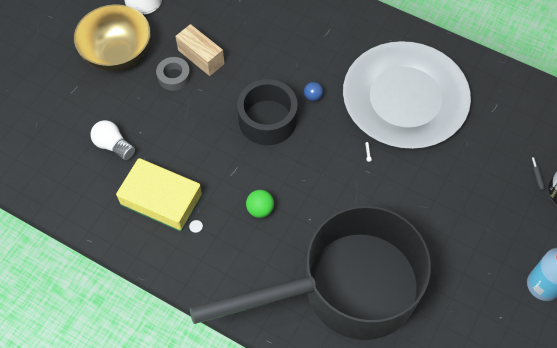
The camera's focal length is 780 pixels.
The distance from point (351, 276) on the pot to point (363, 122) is 262 mm.
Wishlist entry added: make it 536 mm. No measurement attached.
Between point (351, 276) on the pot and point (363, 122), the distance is 262 mm.
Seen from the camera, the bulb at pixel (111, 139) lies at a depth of 1229 mm.
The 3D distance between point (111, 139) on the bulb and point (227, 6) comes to 345 mm.
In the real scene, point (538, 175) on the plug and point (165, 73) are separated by 634 mm, point to point.
